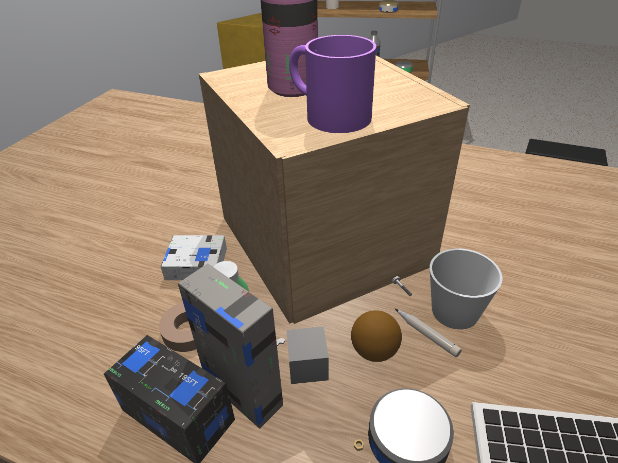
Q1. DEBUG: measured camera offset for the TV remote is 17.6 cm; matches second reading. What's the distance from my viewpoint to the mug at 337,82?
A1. The camera sees the mug at 337,82 at a depth of 47.2 cm.

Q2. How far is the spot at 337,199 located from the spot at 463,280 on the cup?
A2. The vector from the spot at 463,280 on the cup to the spot at 337,199 has a length of 23.4 cm.

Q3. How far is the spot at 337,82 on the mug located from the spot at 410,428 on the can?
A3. The 3D distance between the spot at 337,82 on the mug and the spot at 410,428 on the can comes to 35.9 cm.

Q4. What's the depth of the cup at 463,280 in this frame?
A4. The z-distance from the camera to the cup at 463,280 is 64.4 cm.

